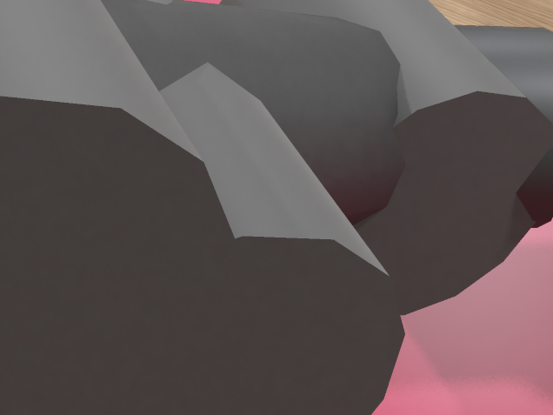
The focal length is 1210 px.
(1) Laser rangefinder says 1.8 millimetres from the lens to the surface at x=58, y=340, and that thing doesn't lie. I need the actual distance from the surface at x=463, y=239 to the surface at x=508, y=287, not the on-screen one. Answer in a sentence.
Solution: I get 132 millimetres.
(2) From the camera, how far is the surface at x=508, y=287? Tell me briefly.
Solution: Roughly 576 millimetres.
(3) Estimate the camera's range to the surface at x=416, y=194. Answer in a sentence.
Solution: The depth is 425 millimetres.
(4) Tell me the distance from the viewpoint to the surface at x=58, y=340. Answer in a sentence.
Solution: About 242 millimetres, going by the photo. Is 1.8 millimetres a typo?
